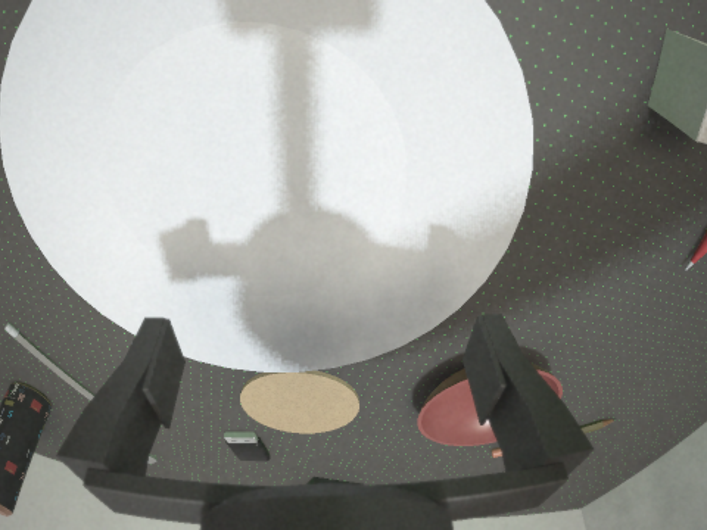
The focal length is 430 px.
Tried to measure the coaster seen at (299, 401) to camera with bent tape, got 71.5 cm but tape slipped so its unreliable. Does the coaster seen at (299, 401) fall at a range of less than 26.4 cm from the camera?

nope

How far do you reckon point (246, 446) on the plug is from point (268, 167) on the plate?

28.7 cm

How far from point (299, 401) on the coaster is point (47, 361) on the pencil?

22.4 cm

